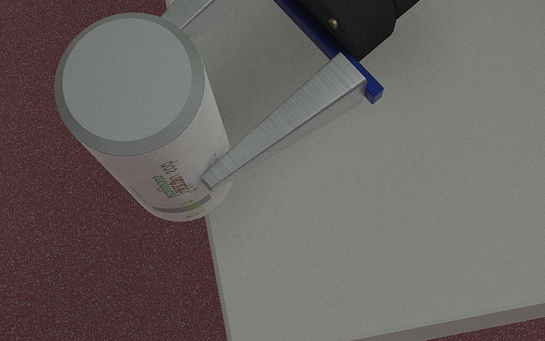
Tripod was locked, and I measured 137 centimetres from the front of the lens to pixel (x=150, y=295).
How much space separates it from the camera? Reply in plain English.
No need to estimate: it's 137 centimetres.
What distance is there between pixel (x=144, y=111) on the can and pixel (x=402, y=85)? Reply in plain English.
Straight line: 34.5 centimetres.
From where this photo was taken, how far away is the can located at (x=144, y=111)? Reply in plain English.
Depth: 28.1 centimetres.
